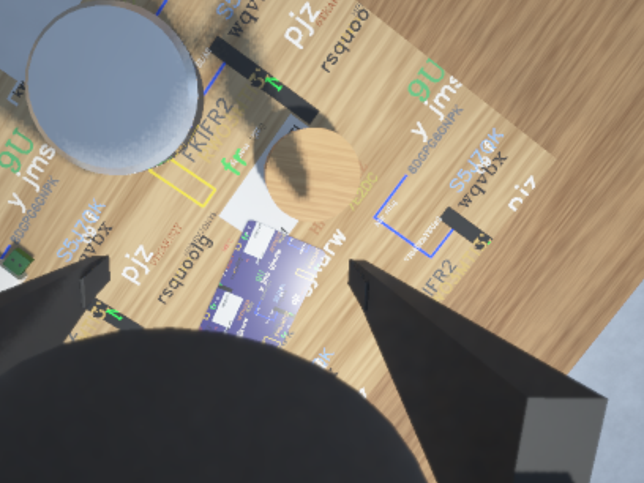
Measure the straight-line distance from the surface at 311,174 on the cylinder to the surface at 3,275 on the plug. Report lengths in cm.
They're about 19.1 cm apart.
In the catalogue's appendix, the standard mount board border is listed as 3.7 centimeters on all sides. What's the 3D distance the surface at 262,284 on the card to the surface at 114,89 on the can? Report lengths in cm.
My estimate is 14.2 cm.
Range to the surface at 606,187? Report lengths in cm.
Around 25.9 cm.
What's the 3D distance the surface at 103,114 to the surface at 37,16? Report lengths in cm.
approx 8.2 cm
